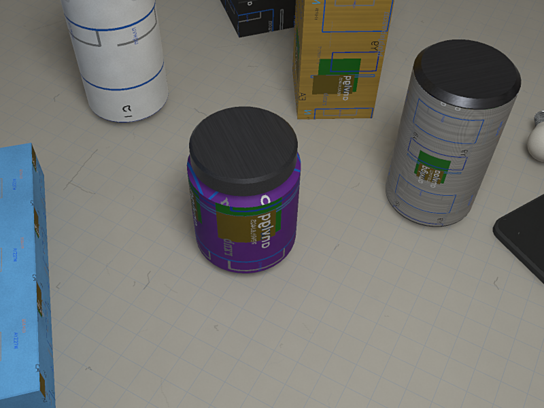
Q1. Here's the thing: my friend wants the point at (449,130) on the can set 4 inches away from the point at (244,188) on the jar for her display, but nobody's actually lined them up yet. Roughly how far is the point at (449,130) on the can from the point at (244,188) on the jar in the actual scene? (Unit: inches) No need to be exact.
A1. 5

